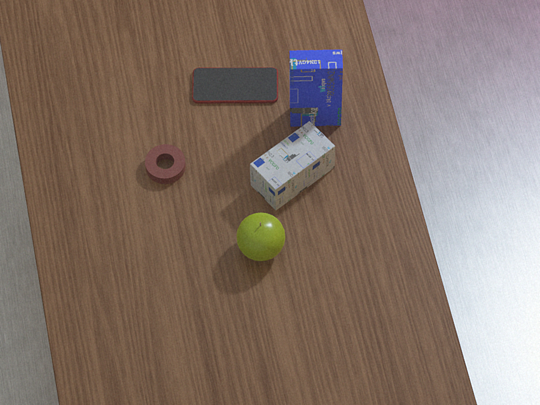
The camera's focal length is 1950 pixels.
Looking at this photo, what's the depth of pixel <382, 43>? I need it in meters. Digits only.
4.42
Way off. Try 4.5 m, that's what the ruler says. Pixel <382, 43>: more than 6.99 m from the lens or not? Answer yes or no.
no
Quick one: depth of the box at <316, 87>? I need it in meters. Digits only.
3.38
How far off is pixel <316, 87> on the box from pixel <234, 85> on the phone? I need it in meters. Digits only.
0.2
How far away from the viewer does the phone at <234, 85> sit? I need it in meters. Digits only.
3.52
